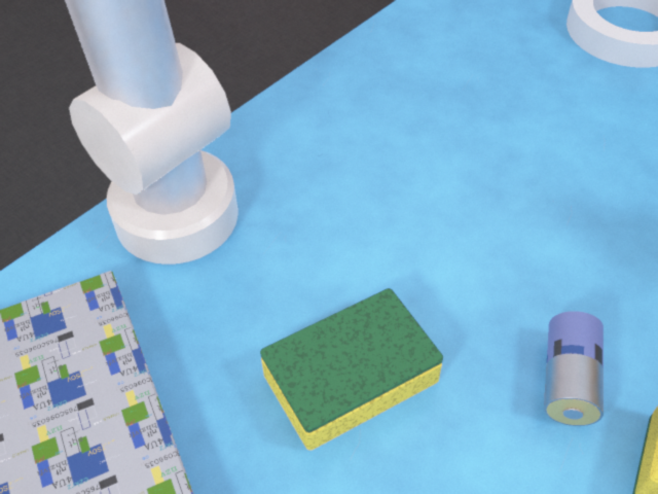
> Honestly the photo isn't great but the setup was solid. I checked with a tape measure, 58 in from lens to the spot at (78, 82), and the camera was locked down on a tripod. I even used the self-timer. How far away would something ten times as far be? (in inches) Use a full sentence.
Going by the figure you gave, it's 580 in.
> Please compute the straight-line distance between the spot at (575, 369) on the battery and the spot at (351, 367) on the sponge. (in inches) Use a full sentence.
Between the spot at (575, 369) on the battery and the spot at (351, 367) on the sponge, the distance is 4 in.
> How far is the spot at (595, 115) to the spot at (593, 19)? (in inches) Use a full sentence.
The direct distance between the spot at (595, 115) and the spot at (593, 19) works out to 3 in.
